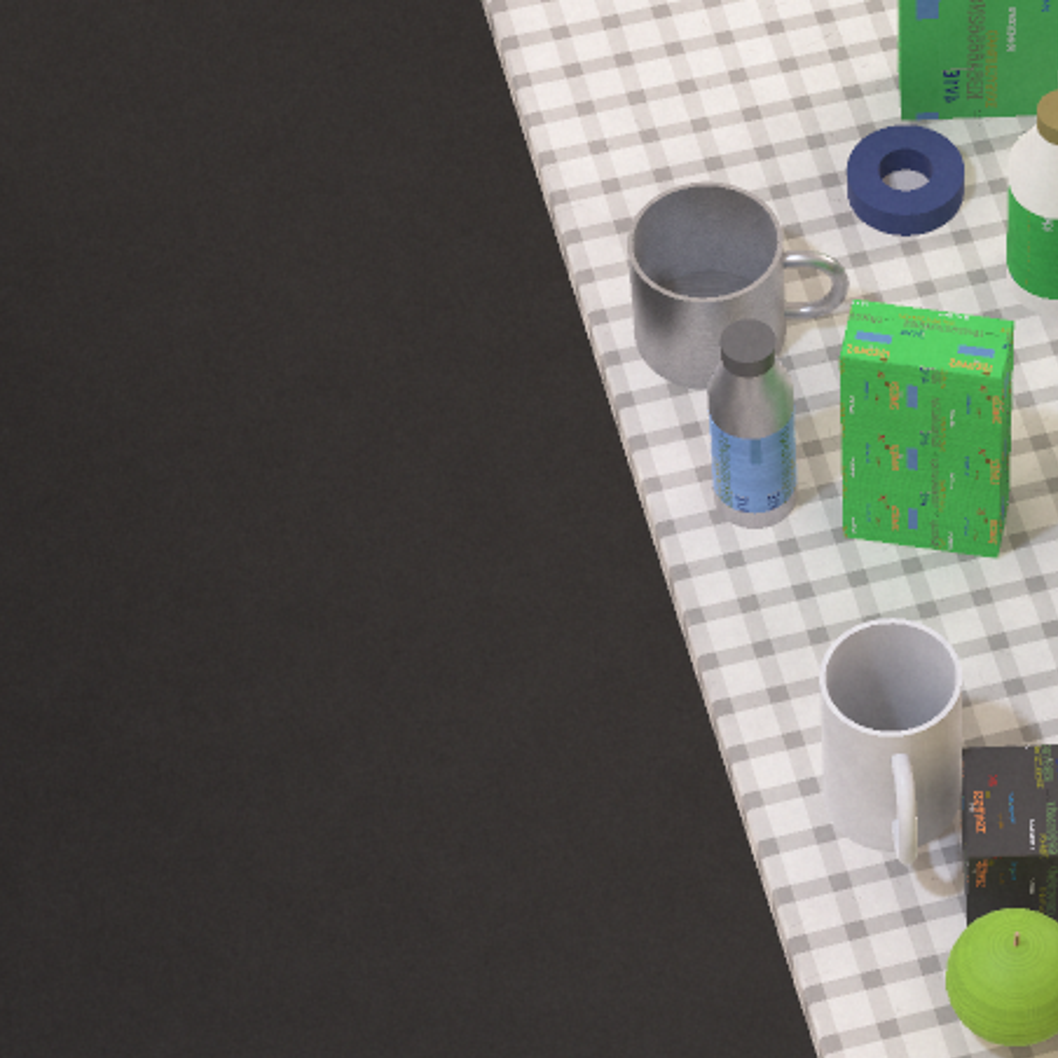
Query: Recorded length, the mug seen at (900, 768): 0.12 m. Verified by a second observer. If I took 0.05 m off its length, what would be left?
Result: It works out to 0.07 m.
